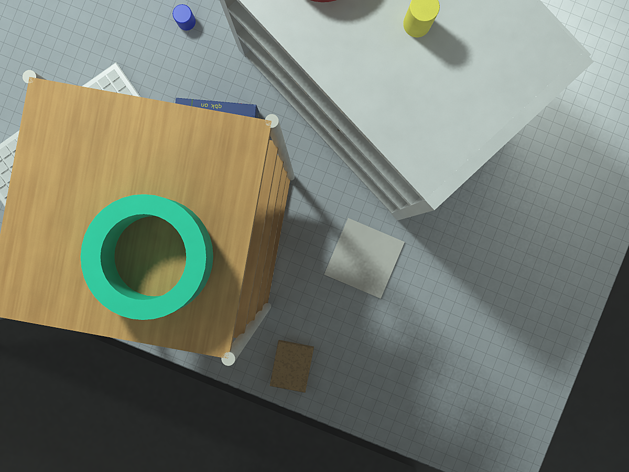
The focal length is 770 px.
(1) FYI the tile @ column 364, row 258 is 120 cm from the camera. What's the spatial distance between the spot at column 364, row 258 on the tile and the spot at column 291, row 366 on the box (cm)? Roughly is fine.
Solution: 20 cm
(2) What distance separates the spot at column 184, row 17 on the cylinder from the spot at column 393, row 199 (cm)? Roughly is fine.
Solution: 43 cm
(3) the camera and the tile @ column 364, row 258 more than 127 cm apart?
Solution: Nope
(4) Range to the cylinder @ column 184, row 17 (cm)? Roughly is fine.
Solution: 117 cm
